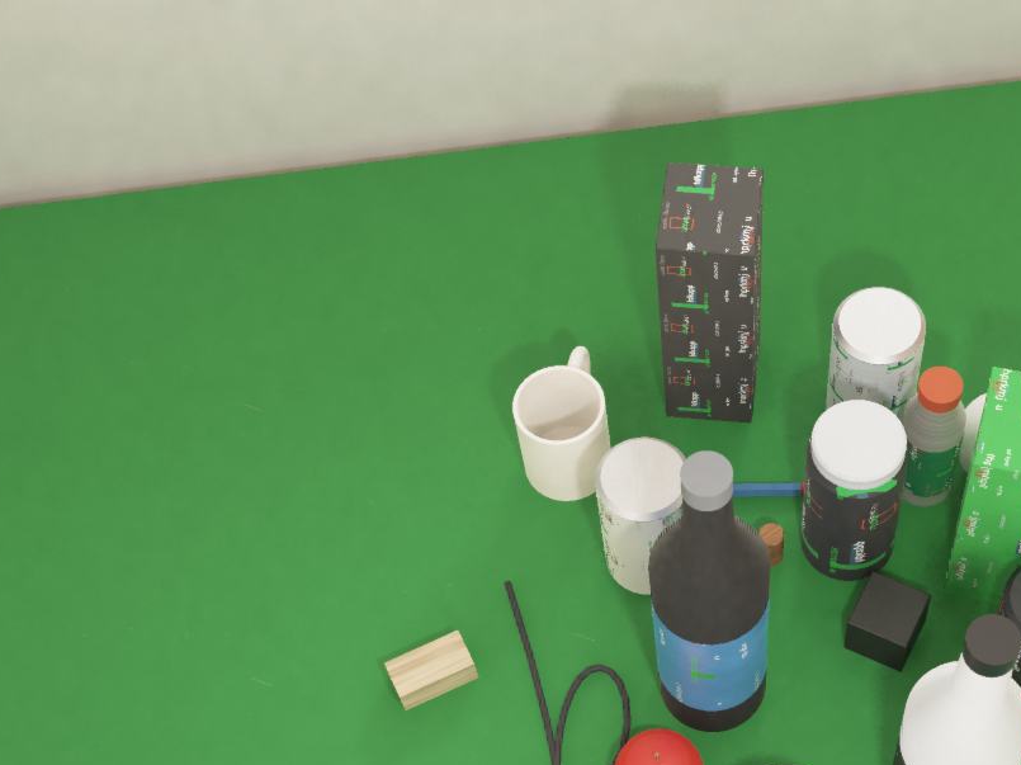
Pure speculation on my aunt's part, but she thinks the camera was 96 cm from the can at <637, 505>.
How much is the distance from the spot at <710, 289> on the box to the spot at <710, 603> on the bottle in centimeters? ~25.2 cm
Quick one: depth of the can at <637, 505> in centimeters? ~120.3 cm
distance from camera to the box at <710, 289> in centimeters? ~122.3 cm
